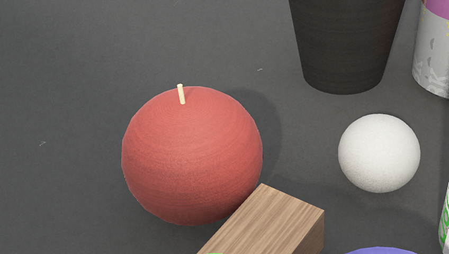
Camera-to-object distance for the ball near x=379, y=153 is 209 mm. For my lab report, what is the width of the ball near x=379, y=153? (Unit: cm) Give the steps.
Distance from the camera ≈ 20.9 cm, as given
Edges: (338, 153), (420, 153)
Span in the image = 420 - 338 = 82 px
Focal length ≈ 530 px
Actual span = distance from the camera × span in the image / focal length = 20.9 × 82 / 530 = 3.2 cm
